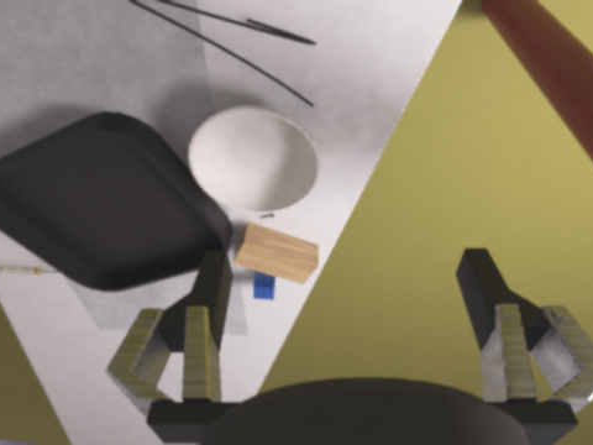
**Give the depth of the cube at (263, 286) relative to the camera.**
0.63 m.

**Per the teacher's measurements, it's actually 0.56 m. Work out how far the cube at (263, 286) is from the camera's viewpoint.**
0.56 m.

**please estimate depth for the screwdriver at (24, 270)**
0.592 m.

